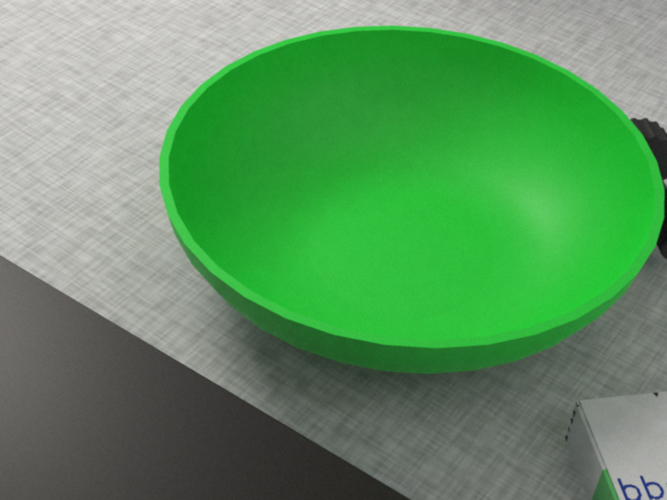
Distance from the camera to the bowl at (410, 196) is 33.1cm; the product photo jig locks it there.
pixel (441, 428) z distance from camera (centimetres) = 27.1
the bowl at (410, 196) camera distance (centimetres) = 33.1
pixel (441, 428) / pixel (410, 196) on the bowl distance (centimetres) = 8.7
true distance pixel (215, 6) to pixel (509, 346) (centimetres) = 22.3
